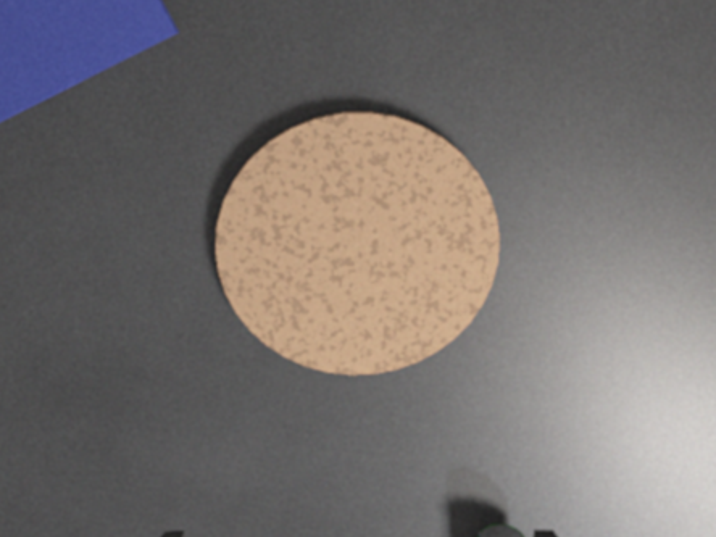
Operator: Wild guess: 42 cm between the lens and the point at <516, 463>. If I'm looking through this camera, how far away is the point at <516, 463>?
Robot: 26.4 cm.
